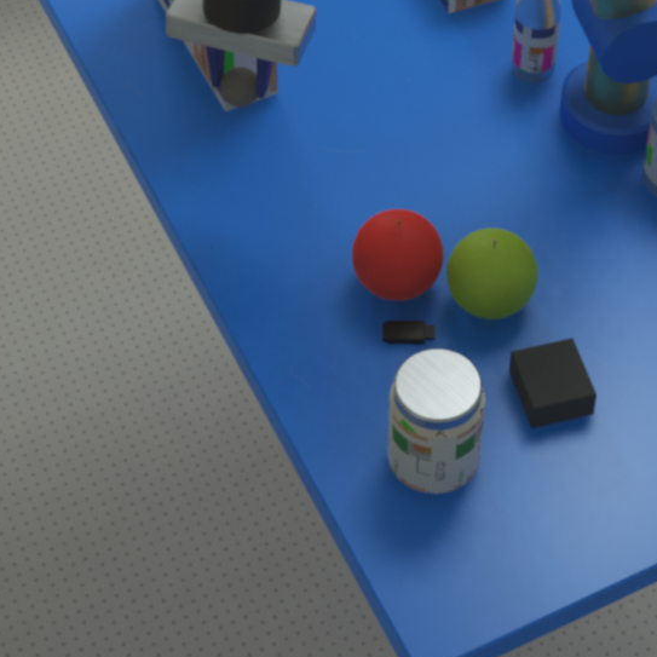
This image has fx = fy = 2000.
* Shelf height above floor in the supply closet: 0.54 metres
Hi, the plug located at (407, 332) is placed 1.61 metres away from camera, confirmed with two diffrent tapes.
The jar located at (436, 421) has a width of 0.07 metres.
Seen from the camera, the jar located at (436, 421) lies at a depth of 1.45 metres.
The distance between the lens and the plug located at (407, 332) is 1.61 metres.
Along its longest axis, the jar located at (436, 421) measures 0.11 metres.
